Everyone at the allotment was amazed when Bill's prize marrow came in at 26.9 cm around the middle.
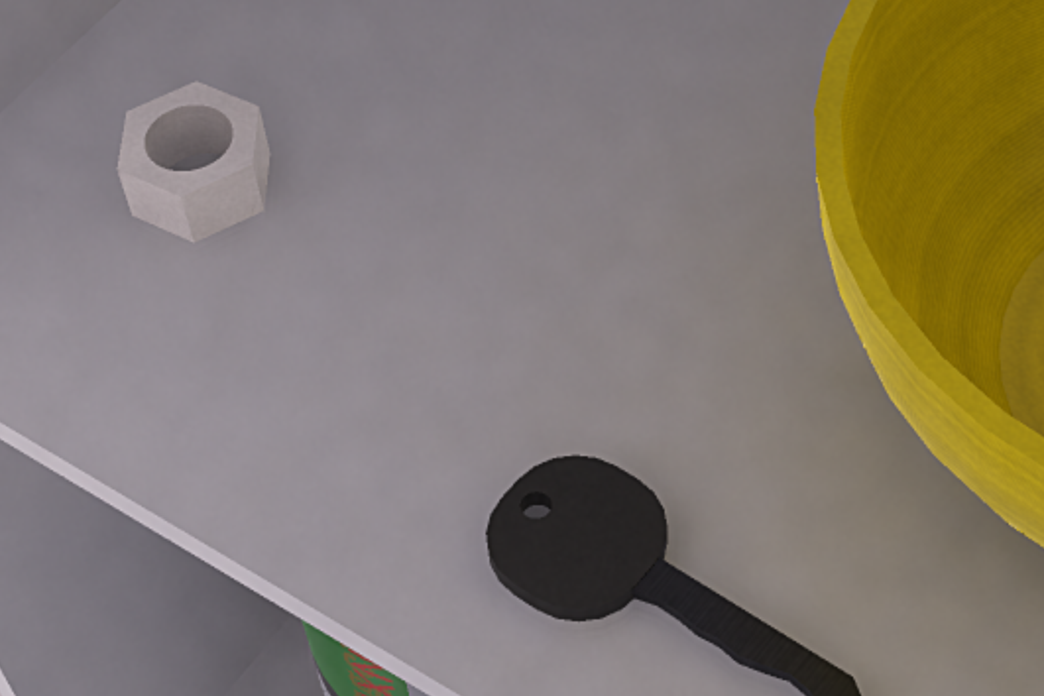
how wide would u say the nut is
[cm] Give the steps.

Depth: about 29.4 cm
Edge pixels: (124, 191), (264, 132)
Size in pixels = sqrt((264 - 124)^2 + (191 - 132)^2) = 152 px
Focal length: about 2080 px
True size = depth * size in pixels / focal length = 29.4 * 152 / 2080 = 2.1 cm
